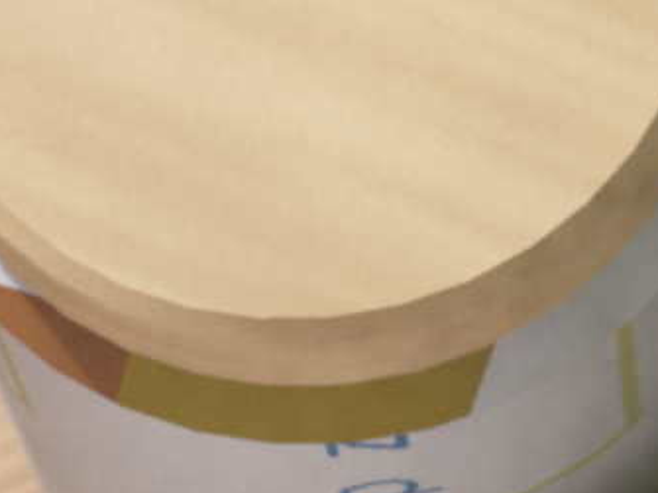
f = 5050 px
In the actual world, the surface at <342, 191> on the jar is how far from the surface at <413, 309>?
That's roughly 1.4 cm.
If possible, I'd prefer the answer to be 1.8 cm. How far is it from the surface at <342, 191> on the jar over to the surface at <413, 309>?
Roughly 1.4 cm.
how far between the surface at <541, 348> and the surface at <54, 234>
Estimated: 4.9 cm.
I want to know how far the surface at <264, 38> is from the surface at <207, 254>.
Looks like 2.3 cm.
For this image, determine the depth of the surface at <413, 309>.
It's 47.3 cm away.
